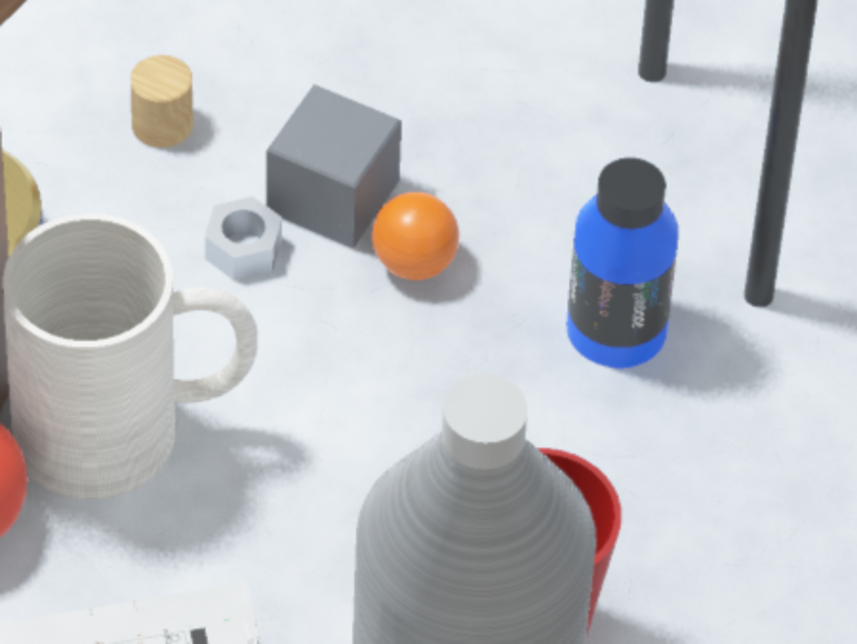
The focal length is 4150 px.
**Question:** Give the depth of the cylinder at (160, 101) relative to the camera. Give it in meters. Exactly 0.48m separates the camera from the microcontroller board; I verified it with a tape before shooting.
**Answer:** 1.92m.

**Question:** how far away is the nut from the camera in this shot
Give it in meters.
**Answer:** 1.88m.

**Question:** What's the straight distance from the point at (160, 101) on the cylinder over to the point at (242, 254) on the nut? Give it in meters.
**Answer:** 0.09m.

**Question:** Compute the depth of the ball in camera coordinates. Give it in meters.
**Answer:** 1.87m.

